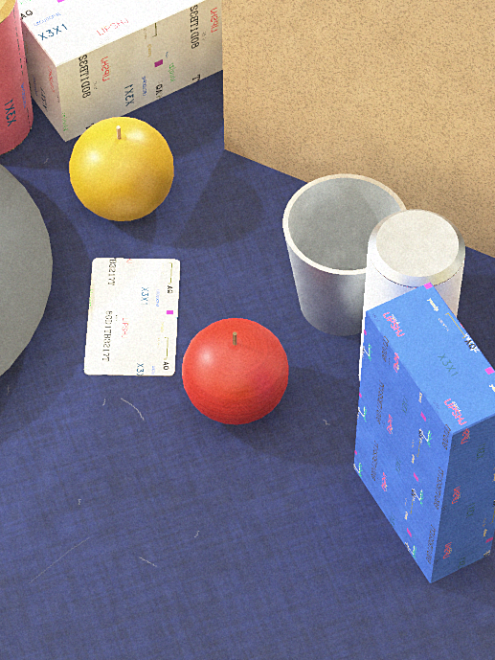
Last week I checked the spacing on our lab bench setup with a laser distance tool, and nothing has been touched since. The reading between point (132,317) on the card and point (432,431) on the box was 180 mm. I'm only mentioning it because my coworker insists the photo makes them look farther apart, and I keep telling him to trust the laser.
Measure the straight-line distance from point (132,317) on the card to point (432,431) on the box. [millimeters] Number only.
180

